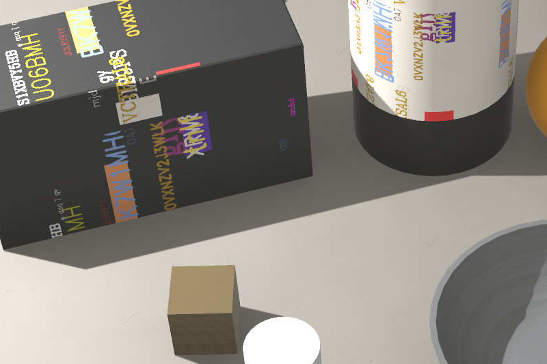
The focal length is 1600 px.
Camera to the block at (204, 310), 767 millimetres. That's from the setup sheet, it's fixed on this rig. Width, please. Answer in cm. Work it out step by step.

Depth = 76.7 cm (from the question)
Opposite edges: (167, 310), (239, 309)
Span in the image = √((239 - 167)² + (310 - 309)²) = 72 px
True span = depth × span in the image / focal length = 76.7 × 72 / 1600 = 3.5 cm
